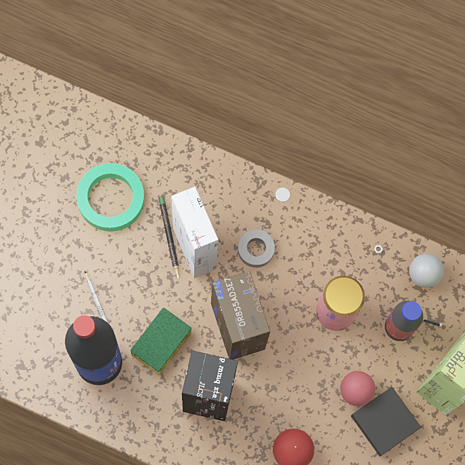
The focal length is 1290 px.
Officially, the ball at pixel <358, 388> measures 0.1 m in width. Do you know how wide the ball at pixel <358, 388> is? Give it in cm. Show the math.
True size ≈ 10.0 cm (your figure)
No estimate is needed, so the answer is 10.0 cm.
